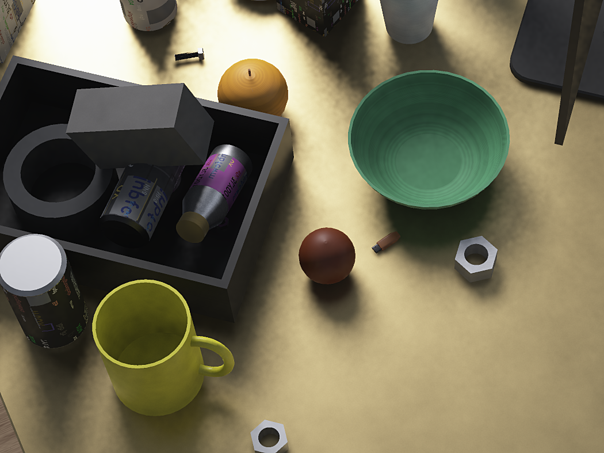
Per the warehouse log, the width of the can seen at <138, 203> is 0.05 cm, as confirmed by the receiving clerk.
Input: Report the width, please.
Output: It looks closer to 0.05 m, so I'd double-check that 0.05 cm.
